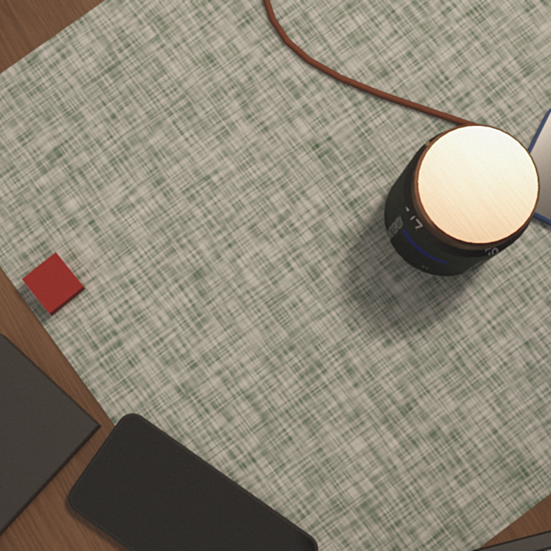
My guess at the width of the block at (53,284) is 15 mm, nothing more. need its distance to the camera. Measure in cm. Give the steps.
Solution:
Physical span ≈ 2.6 cm
Edge pixels: (36, 297), (70, 270)
Span in pixels = √((70 − 36)² + (297 − 270)²) = 43 px
Focal length ≈ 1280 px
Depth = focal length × physical span ÷ span in pixels = 1280 × 2.6 ÷ 43 = 77.4 cm
